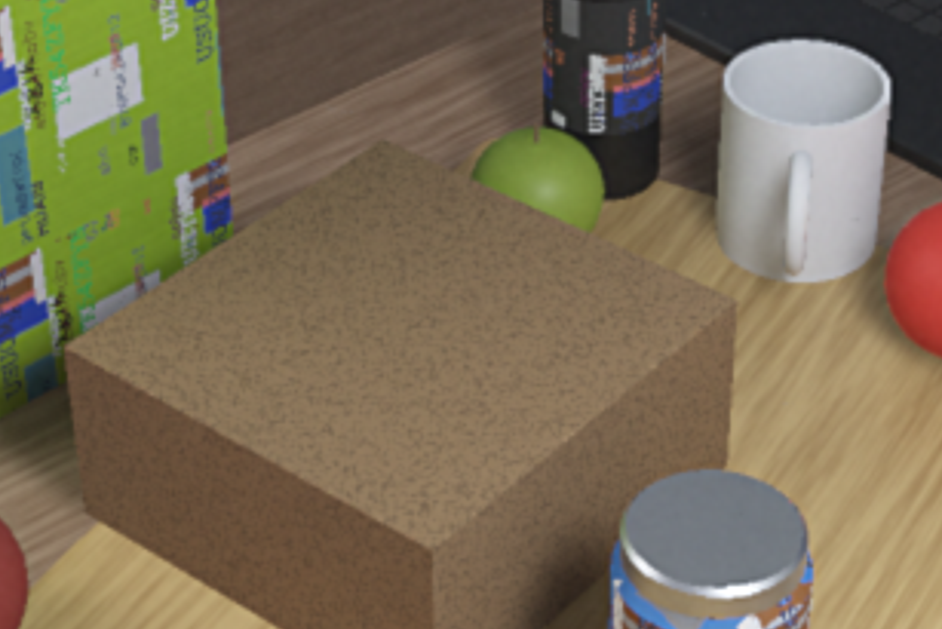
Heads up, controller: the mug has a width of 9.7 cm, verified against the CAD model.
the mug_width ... 9.7 cm
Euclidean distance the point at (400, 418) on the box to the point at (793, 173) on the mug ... 33.2 cm
